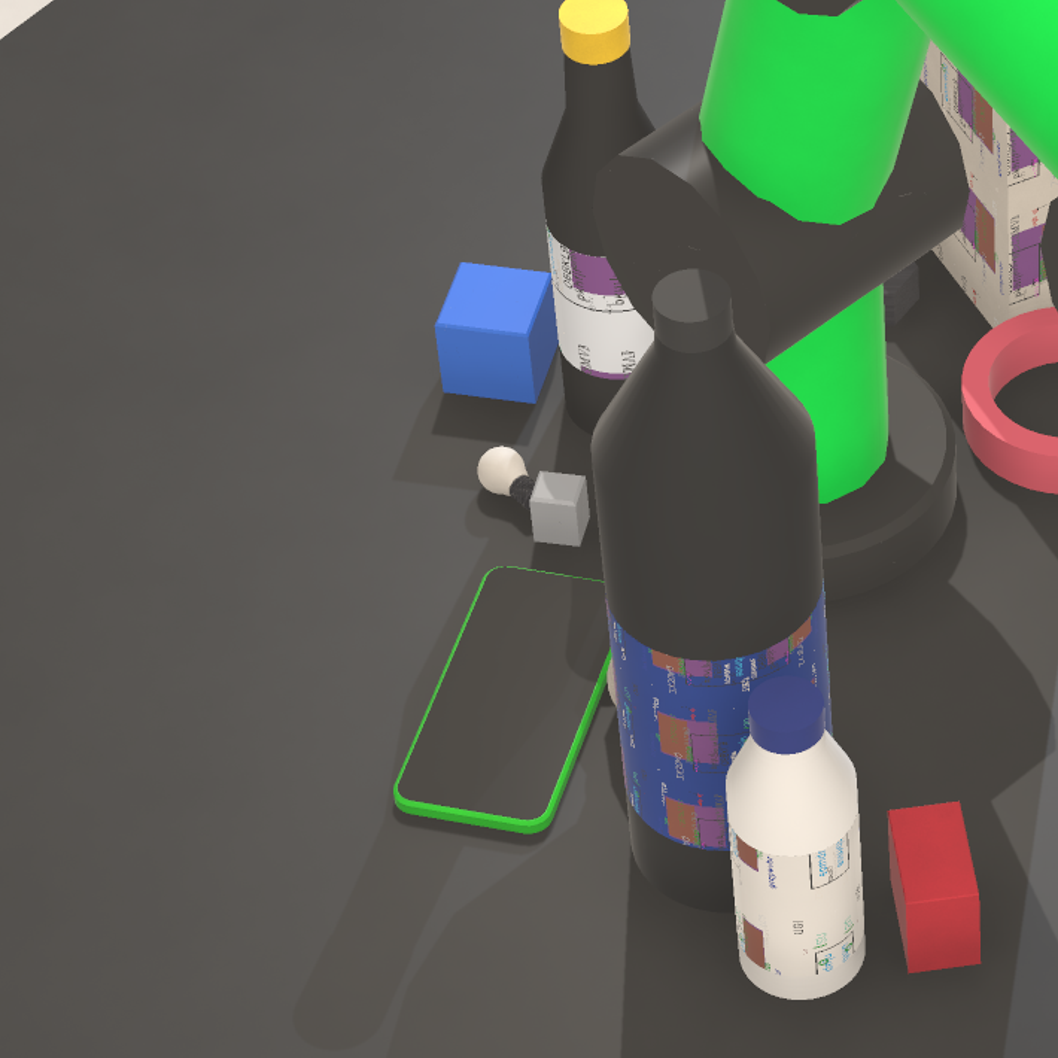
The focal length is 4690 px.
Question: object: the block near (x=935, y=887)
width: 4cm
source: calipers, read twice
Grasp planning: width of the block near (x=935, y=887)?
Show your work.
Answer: Actual span = 4.0 cm (your figure)
No estimate is needed, so the answer is 4.0 cm.
